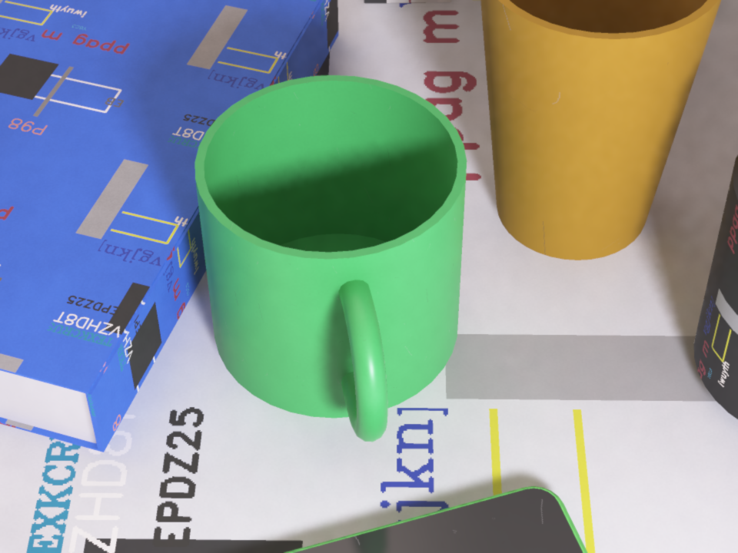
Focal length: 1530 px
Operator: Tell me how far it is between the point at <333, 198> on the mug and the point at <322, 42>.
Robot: About 11cm.
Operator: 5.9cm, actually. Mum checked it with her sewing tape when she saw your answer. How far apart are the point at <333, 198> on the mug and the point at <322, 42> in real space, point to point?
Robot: 5.9cm.
